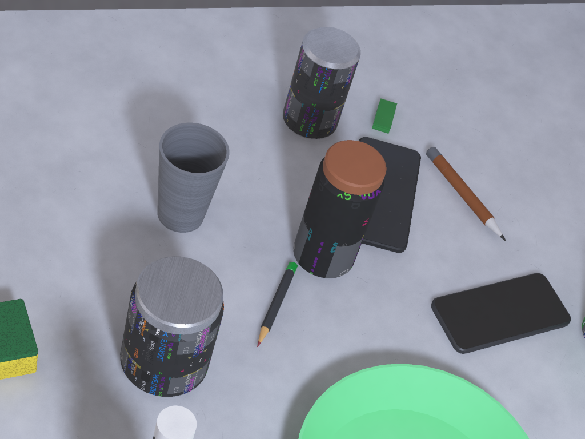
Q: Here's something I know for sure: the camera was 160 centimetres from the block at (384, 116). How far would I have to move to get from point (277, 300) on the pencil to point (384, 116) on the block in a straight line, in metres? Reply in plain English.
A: Taking depth into account, point (277, 300) on the pencil and point (384, 116) on the block are 0.32 m apart.
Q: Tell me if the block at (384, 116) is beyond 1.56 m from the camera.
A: yes
